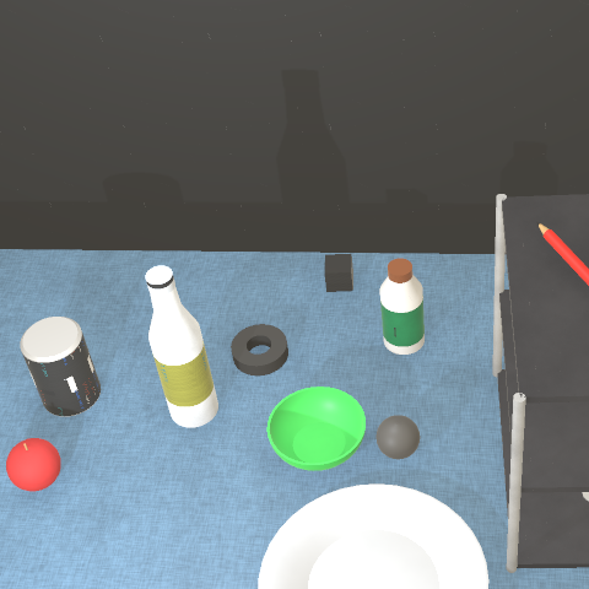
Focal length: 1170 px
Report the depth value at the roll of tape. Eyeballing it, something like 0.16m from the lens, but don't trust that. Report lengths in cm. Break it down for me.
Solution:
True size: about 7.2 cm
Edge pixels: (231, 349), (287, 349)
Size in the image = 287 - 231 = 56 px
Depth = focal length * true size / size in the image = 1170 * 7.2 / 56 = 150.4 cm
